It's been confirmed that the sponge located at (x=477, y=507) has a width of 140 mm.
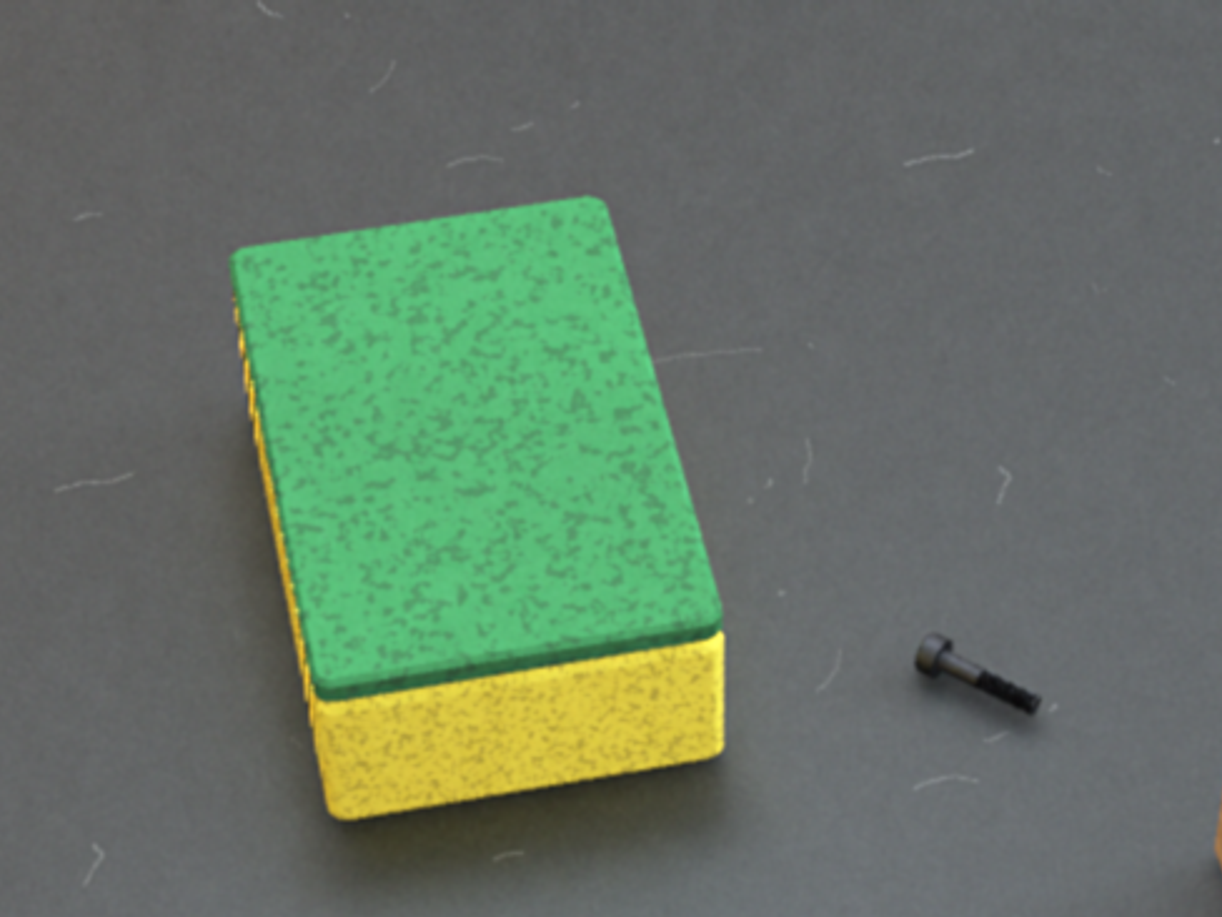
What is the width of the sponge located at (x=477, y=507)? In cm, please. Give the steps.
True size ≈ 14.0 cm (from the question)
There's nothing to calculate: the width is 14.0 cm.
